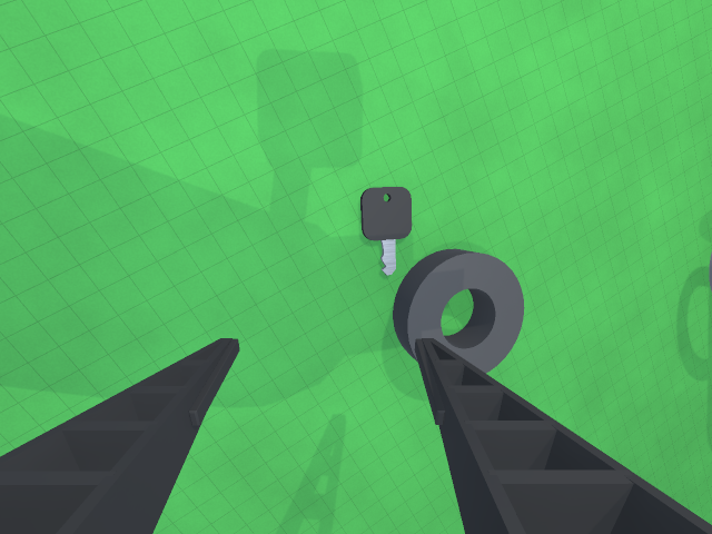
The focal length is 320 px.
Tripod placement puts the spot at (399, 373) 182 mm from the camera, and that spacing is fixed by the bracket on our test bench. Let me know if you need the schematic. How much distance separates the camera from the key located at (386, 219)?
162 mm
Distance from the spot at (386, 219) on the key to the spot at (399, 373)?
86 mm
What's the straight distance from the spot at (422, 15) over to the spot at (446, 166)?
71 mm
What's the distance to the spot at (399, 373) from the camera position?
182 mm
